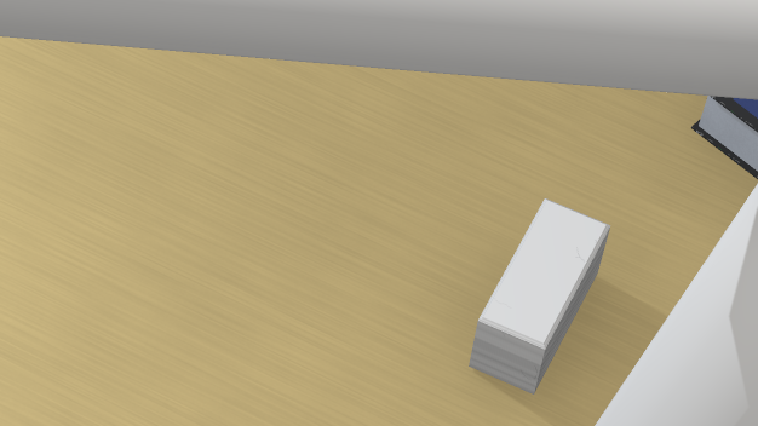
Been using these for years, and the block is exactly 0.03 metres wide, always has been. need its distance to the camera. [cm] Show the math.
Actual size = 3.0 cm (your figure)
Edge pixels: (502, 276), (574, 314)
Size in pixels = sqrt((574 - 502)^2 + (314 - 276)^2) = 81 px
Focal length ≈ 2410 px
Distance = focal length * actual size / size in pixels = 2410 * 3.0 / 81 = 89.3 cm
